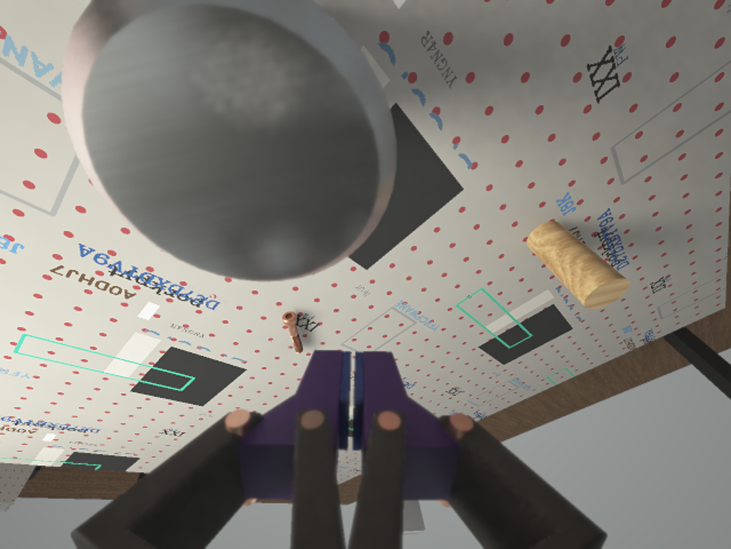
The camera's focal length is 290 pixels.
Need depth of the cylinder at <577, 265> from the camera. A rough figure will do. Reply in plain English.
Somewhere near 21 centimetres.
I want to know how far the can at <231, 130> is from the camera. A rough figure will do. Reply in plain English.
Depth: 4 centimetres.
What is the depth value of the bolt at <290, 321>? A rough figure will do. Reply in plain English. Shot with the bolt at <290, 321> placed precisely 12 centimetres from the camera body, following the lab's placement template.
The stated value is 12 centimetres.
